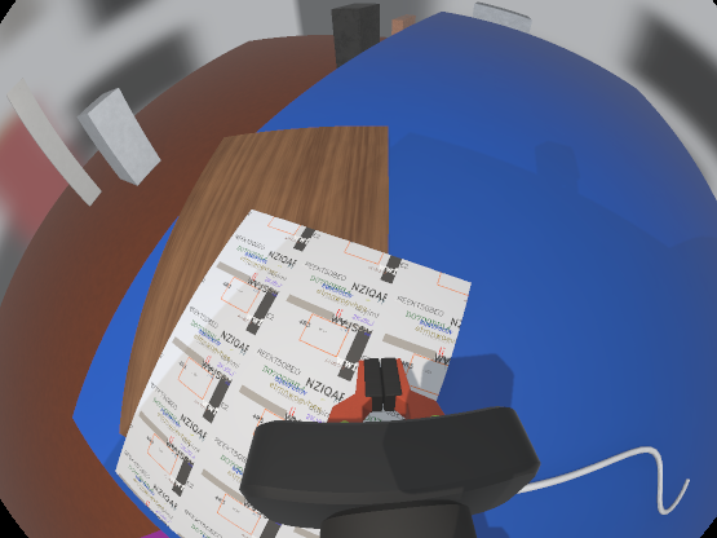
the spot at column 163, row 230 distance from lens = 1441 mm
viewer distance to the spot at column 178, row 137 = 2008 mm
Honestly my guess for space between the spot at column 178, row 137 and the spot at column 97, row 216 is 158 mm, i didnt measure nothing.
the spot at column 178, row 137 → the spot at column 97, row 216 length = 1093 mm
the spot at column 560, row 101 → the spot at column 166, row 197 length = 2215 mm
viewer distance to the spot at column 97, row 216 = 1616 mm
